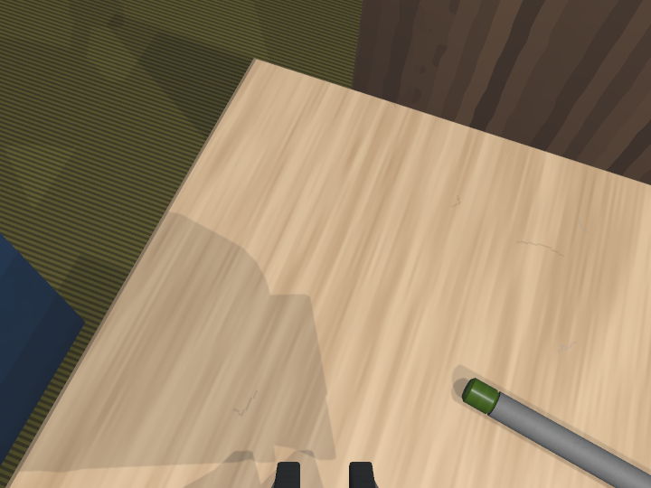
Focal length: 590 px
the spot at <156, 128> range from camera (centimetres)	109.7
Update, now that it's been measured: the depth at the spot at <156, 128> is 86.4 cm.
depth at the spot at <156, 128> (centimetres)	86.4
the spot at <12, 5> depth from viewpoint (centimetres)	95.9
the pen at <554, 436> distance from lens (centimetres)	13.5
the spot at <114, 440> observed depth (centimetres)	13.6
